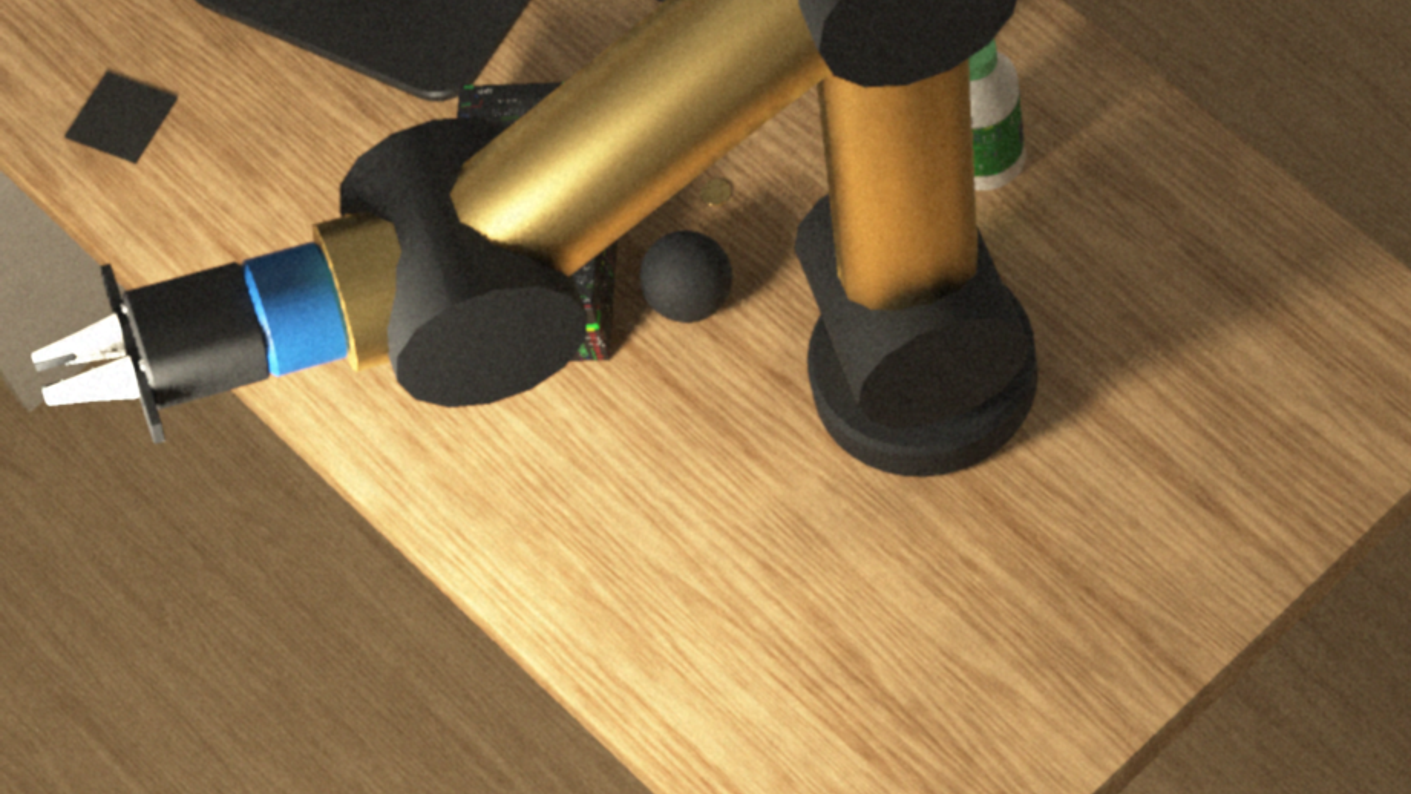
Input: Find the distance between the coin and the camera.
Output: I'd estimate 2.16m.
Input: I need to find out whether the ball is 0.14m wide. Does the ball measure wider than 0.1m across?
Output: no
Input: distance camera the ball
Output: Looks like 2.08m.
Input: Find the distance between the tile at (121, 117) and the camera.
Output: Maybe 2.23m.
